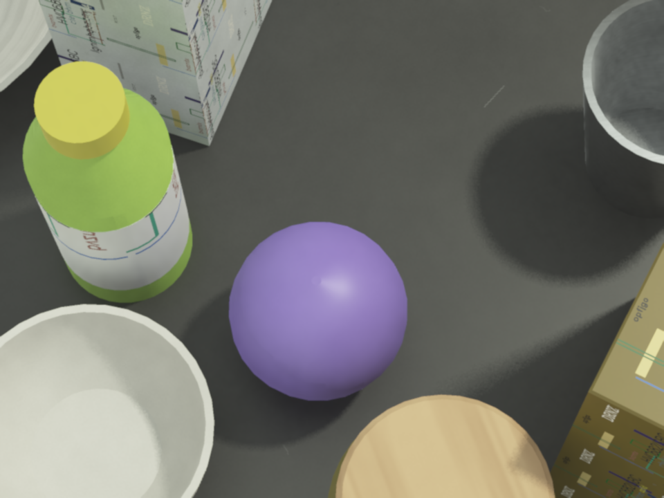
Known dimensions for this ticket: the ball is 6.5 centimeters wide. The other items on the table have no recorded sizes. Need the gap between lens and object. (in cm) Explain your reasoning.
Real span ~ 6.5 cm (given)
Edges: (229, 311), (407, 311)
Span in the image = 407 - 229 = 178 px
Focal length ~ 1660 px
Distance from the camera = focal length * real span / span in the image = 1660 * 6.5 / 178 = 60.6 cm
